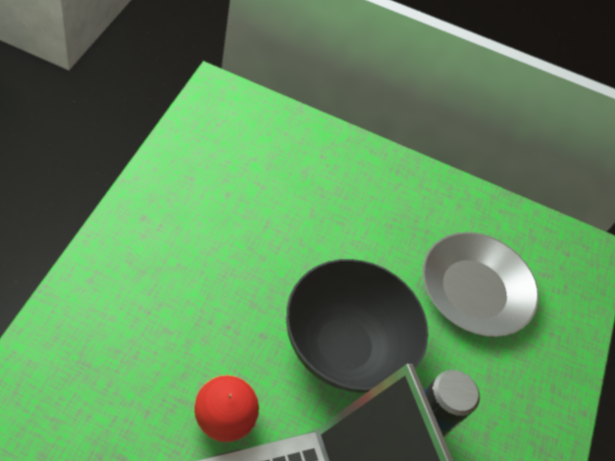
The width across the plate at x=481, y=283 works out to 164 millimetres.
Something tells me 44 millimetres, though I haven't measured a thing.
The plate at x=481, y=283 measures 164 millimetres across.
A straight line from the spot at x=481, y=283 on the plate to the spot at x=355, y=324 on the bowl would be 204 millimetres long.
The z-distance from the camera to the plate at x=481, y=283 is 1037 millimetres.
